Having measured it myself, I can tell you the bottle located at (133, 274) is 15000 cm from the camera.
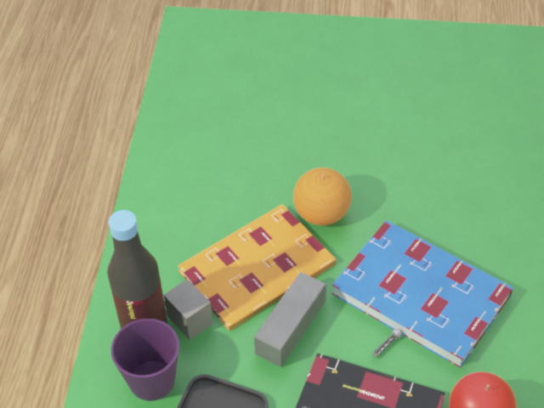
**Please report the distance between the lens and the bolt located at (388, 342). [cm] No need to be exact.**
132 cm

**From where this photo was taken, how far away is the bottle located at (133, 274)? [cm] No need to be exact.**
That 15000 cm doesn't fit this picture. I'd estimate 121 cm.

